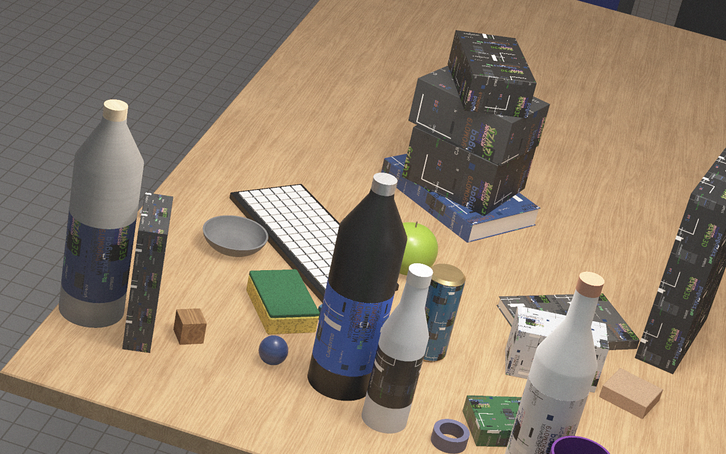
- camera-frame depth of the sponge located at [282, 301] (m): 2.08
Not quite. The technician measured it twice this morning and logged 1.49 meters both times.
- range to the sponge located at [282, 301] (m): 1.49
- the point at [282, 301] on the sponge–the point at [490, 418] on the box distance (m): 0.24
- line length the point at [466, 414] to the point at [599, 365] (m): 0.16
